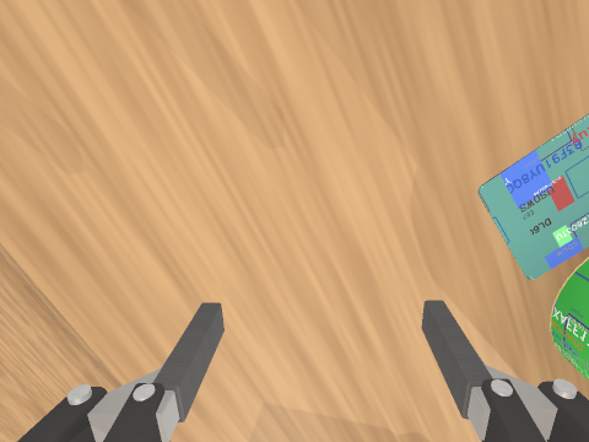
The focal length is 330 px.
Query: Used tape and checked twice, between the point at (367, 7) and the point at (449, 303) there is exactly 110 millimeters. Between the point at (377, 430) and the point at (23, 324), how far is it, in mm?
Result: roughly 345 millimeters
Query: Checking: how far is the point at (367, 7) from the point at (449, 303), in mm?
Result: 110 millimeters
